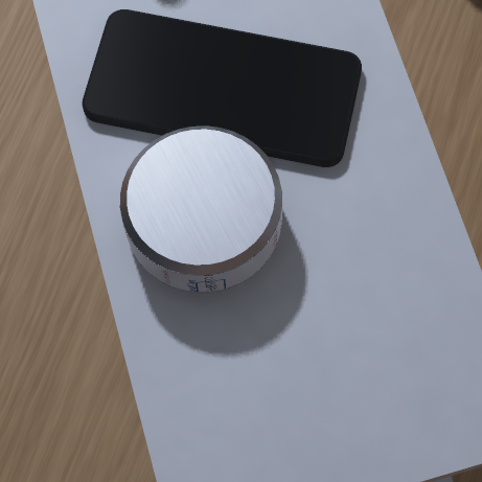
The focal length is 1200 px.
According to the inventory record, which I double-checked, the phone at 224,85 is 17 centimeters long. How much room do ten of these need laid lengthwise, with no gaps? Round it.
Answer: 170 centimeters
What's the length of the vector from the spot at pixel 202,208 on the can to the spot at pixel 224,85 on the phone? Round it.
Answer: 10 centimeters
